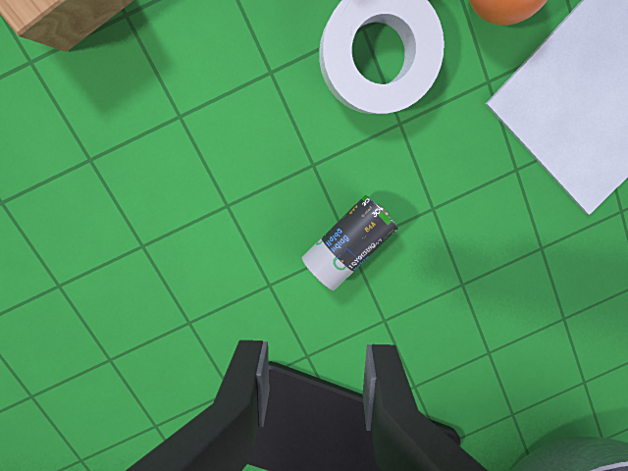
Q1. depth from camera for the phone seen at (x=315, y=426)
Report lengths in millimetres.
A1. 275 mm.

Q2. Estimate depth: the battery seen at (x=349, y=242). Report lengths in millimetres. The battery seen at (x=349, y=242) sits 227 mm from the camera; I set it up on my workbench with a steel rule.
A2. 227 mm.

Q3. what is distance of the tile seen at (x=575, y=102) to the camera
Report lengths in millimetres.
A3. 241 mm.

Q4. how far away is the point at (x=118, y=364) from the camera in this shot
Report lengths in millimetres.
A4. 260 mm.

